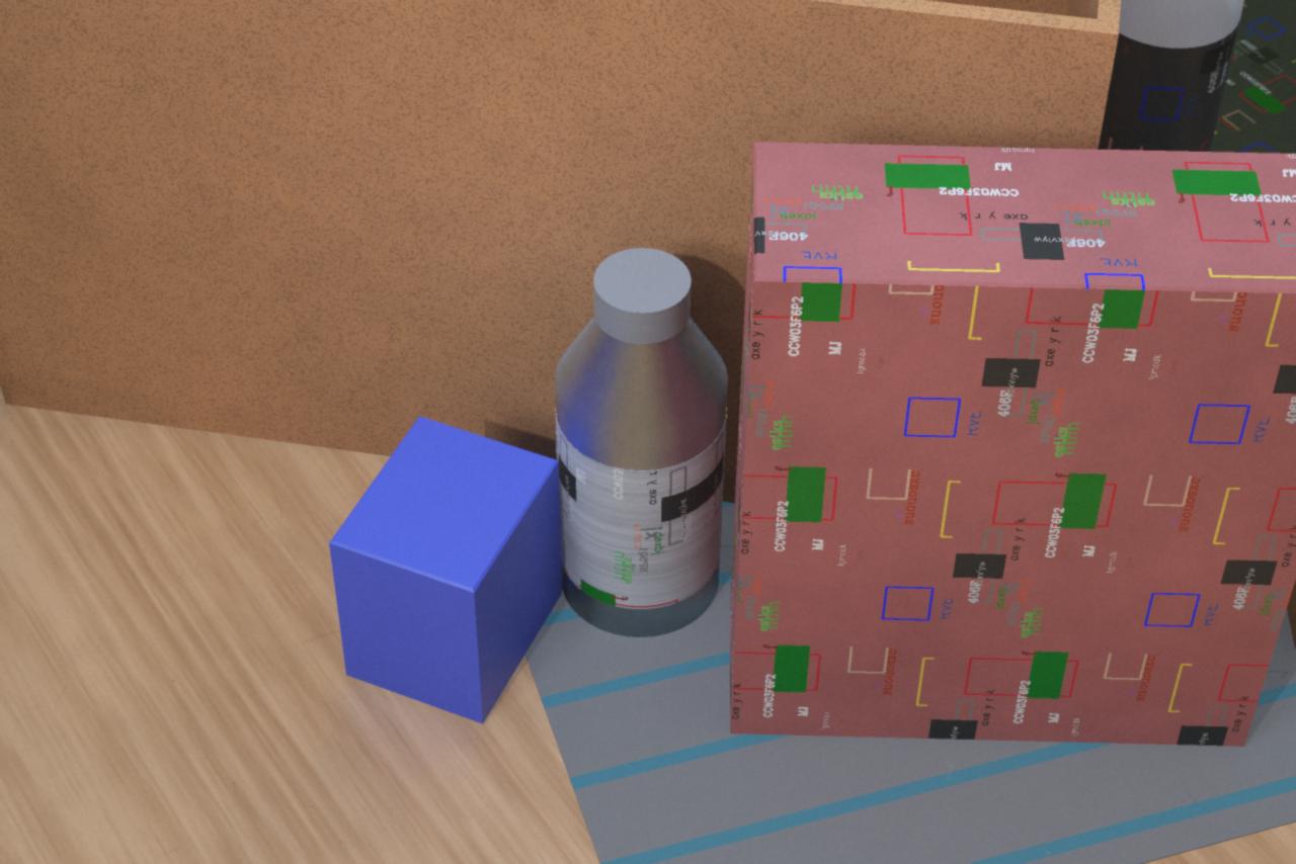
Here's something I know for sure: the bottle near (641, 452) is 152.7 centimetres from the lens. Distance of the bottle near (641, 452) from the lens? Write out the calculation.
Distance = 152.7 cm (your figure)
There's nothing to calculate: the depth is 152.7 cm.
